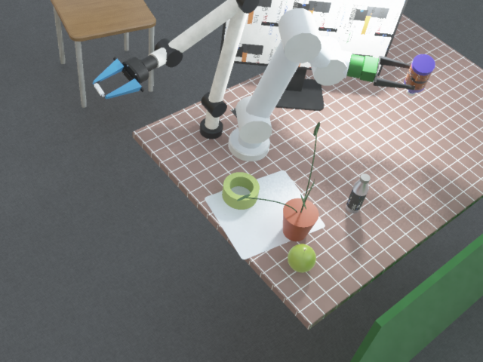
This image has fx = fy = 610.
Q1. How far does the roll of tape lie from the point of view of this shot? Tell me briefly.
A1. Somewhere near 1.96 metres.

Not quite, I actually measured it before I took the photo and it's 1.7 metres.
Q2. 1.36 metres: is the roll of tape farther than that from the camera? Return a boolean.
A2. True

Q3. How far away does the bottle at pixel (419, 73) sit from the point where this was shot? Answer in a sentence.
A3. That's 1.6 metres.

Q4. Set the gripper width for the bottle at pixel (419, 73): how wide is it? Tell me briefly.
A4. 0.06 metres wide.

